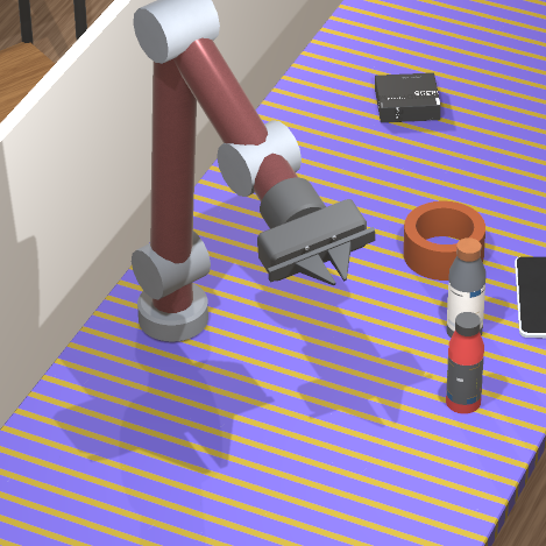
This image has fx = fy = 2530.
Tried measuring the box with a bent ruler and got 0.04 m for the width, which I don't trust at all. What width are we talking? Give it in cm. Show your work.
Distance from the camera ≈ 354.0 cm
Endpoints: (376, 99), (438, 96)
Span in pixels = √((438 - 376)² + (99 - 96)²) = 62 px
Actual span = distance from the camera × span in pixels / focal length = 354.0 × 62 / 2530 = 8.7 cm
